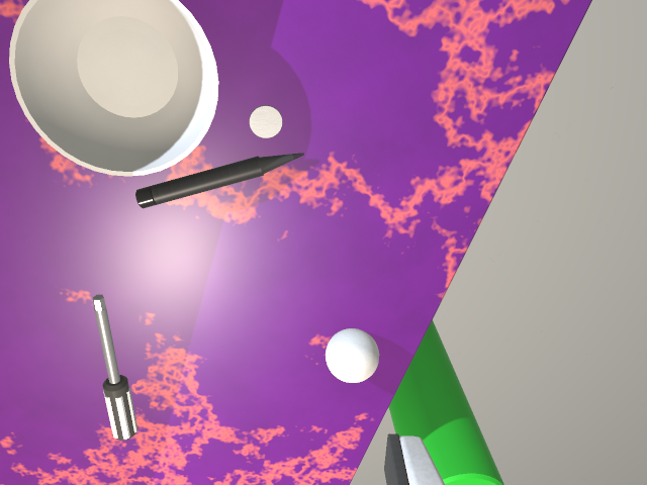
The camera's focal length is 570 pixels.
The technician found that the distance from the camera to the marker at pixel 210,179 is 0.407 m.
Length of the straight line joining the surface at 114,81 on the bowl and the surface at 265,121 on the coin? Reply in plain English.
0.104 m
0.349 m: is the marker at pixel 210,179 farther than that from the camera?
Yes
